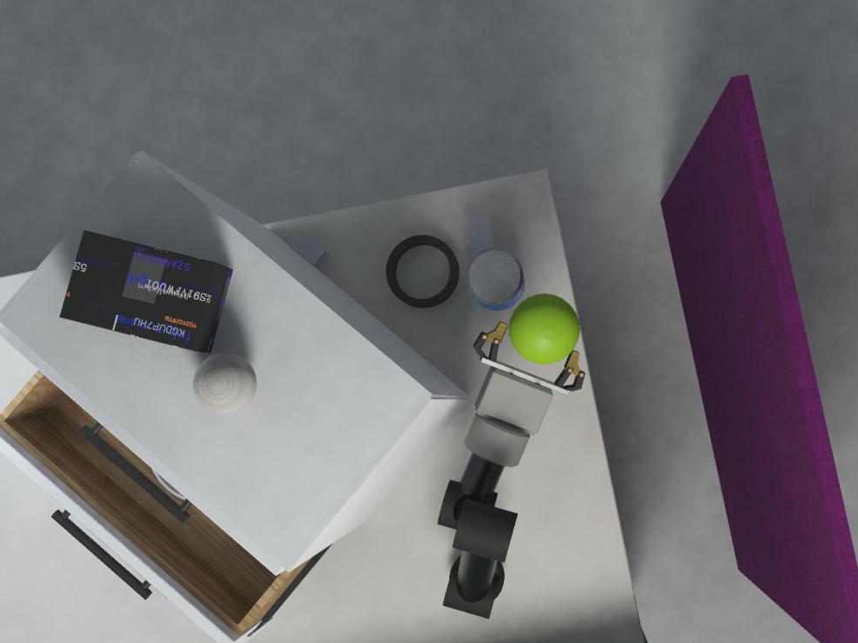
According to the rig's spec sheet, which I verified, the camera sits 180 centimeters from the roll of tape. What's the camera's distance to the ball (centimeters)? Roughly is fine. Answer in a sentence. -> That's 118 centimeters.
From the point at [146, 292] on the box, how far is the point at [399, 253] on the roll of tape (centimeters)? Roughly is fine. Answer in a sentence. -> It comes to 64 centimeters.
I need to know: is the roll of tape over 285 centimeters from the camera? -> Nope.
